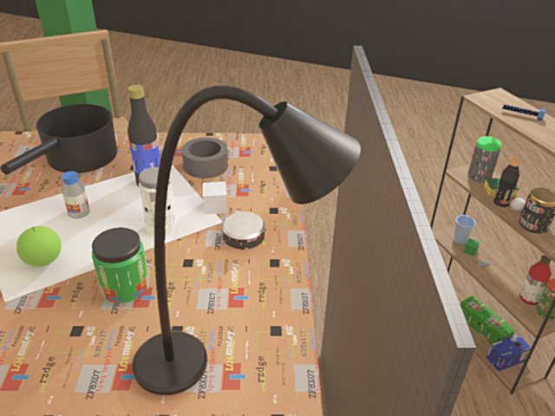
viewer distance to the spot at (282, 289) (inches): 38.7
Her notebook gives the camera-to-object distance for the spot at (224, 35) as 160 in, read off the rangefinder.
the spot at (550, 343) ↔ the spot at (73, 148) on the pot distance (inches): 68.2
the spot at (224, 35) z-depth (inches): 160
